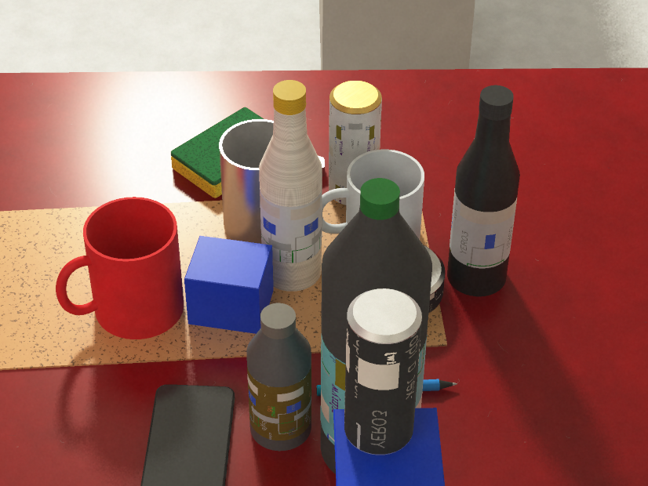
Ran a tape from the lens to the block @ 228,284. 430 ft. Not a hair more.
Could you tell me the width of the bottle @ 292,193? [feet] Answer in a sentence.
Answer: I'd estimate 0.2 ft.
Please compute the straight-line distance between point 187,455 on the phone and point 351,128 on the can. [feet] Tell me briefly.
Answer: About 1.2 ft apart.
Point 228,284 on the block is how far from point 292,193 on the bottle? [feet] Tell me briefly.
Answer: Just about 0.3 ft.
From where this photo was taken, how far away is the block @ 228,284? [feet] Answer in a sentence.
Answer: I think there's been a mix-up: it looks like 4.5 ft, not 430 ft.
